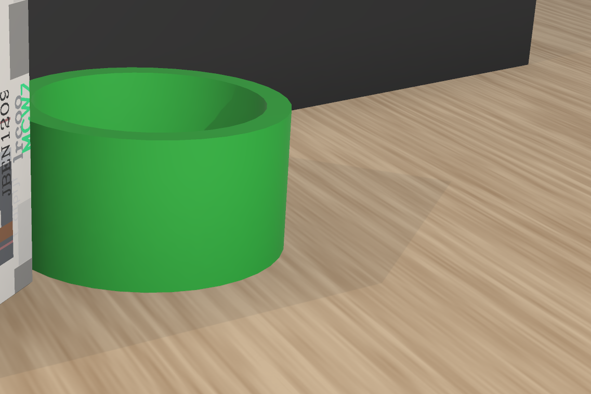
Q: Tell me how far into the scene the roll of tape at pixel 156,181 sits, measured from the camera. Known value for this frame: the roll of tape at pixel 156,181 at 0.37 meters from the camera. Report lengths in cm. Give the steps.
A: Depth ~ 37.0 cm, as given
There's nothing to calculate: the depth is 37.0 cm.
